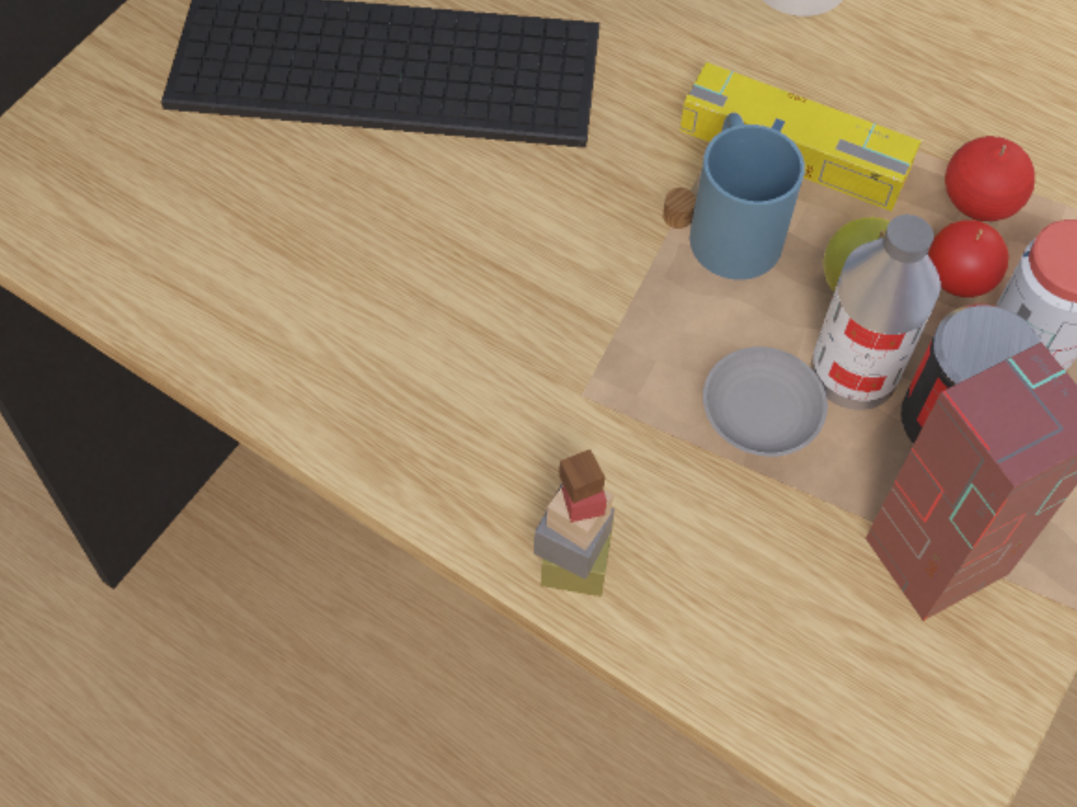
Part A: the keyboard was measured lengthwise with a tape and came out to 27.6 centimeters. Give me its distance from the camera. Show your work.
True size ~ 27.6 cm (from the question)
Edges: (178, 47), (593, 85)
Size in pixels = sqrt((593 - 178)**2 + (85 - 47)**2) = 417 px
Focal length ~ 1520 px
Distance from the camera = focal length * true size / size in pixels = 1520 * 27.6 / 417 = 100.6 cm
